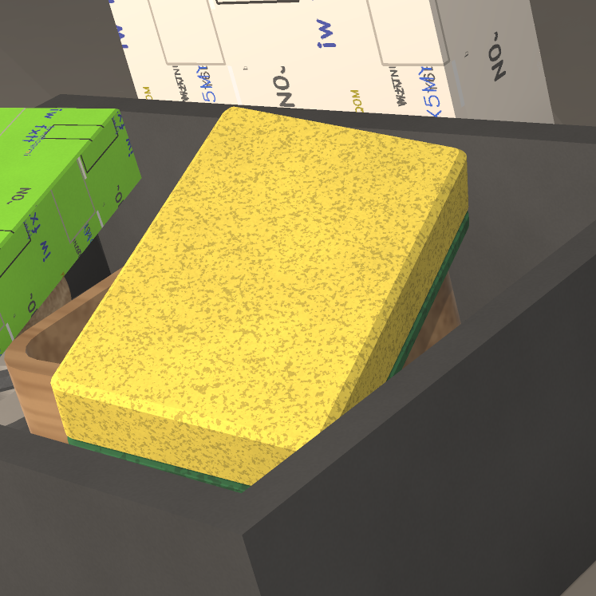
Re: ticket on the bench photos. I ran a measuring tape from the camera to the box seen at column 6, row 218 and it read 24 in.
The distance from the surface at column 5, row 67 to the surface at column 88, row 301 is 24.7 in.
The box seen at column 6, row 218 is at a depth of 24 in.
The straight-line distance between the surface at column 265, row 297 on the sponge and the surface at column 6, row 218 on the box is 5.6 in.
